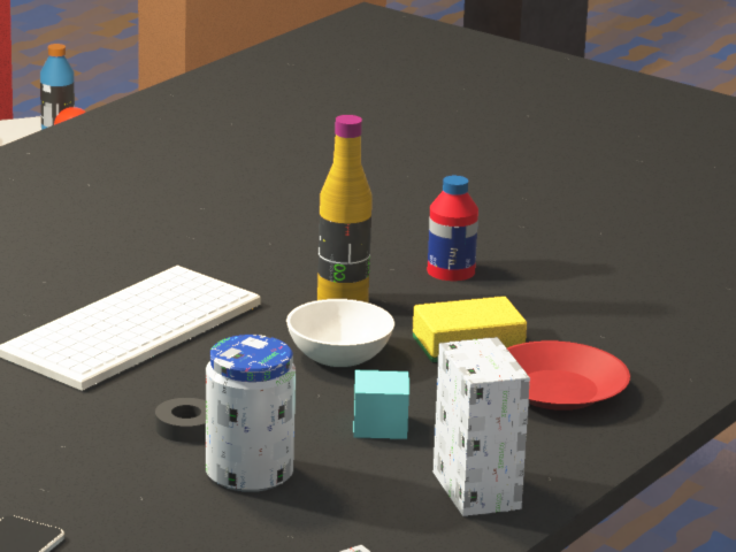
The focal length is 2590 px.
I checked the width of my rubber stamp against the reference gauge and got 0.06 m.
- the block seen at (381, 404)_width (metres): 0.06
